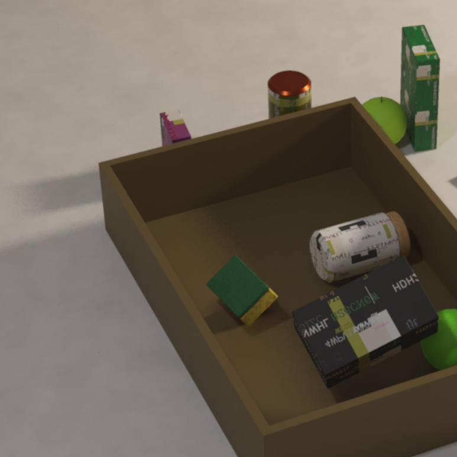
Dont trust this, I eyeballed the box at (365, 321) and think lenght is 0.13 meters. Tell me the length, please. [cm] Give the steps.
Depth ≈ 225.7 cm
Opposite edges: (307, 351), (424, 291)
Apparent size = √((424 - 307)² + (351 - 291)²) = 131 px
Focal length ≈ 1790 px
Actual size = depth · apparent size / focal length = 225.7 · 131 / 1790 = 16.5 cm
